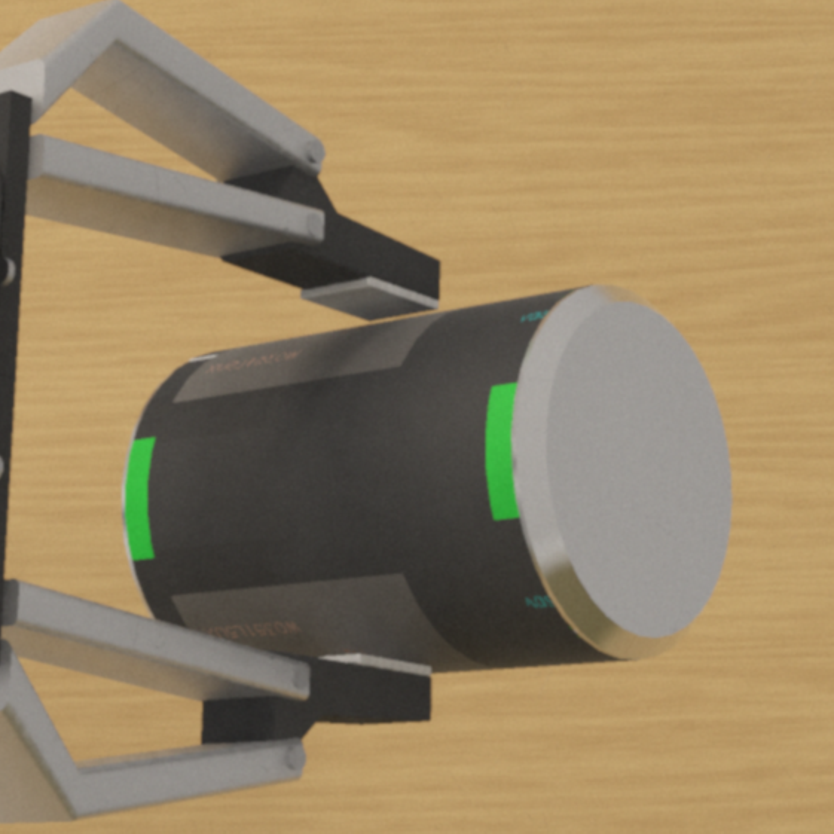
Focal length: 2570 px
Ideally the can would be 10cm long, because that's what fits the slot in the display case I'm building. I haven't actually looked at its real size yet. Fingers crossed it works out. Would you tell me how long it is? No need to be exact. About 13cm.
